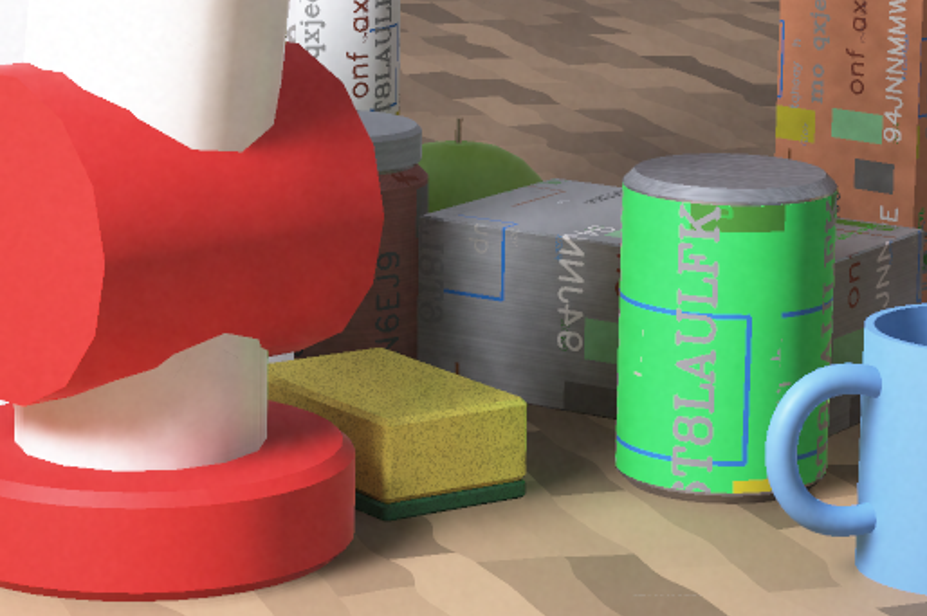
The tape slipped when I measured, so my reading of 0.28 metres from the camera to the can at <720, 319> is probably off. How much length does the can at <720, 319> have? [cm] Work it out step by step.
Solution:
Distance ~ 128.6 cm
Edge pixels: (721, 503), (730, 154)
Span in pixels = sqrt((730 - 721)**2 + (503 - 154)**2) = 349 px
Focal length ~ 3730 px
True span = distance * span in pixels / focal length = 128.6 * 349 / 3730 = 12.0 cm
